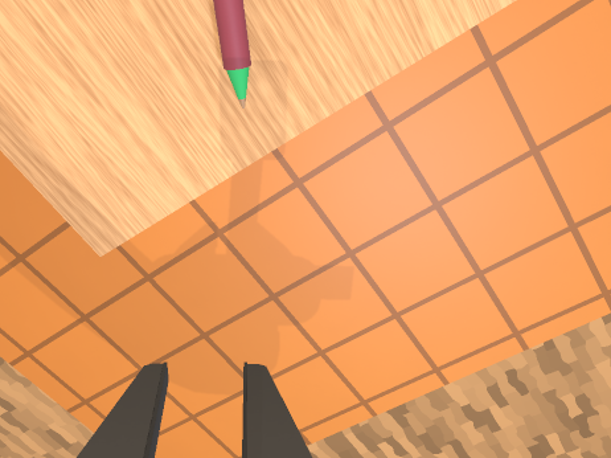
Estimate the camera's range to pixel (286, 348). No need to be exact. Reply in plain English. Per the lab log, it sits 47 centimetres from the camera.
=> 47 centimetres, going by the figure you gave.
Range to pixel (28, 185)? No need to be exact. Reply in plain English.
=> The depth is 38 centimetres.
